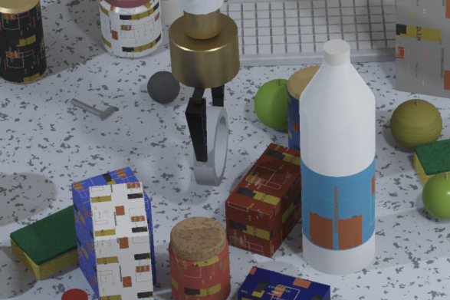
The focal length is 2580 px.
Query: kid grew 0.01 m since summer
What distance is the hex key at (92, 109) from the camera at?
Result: Approximately 3.35 m
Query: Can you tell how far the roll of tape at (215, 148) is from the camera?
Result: Approximately 3.13 m
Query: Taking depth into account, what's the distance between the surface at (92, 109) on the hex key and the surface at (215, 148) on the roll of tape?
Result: Approximately 0.28 m
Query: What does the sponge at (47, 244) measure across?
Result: Approximately 0.07 m
